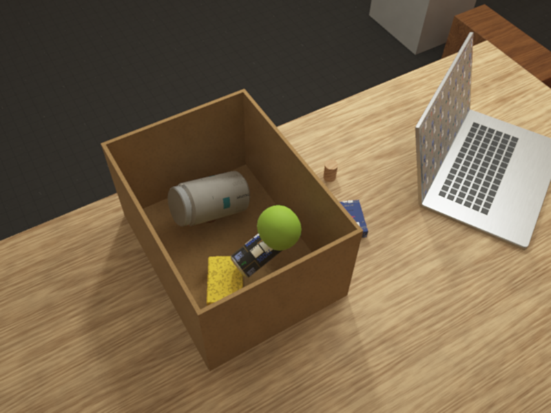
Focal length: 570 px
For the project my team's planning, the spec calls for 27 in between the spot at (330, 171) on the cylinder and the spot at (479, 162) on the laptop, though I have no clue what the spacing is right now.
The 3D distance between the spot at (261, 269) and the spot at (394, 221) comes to 12.2 in.
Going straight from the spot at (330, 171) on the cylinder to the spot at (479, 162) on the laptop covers 13.9 in.
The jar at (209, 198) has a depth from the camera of 43.3 in.
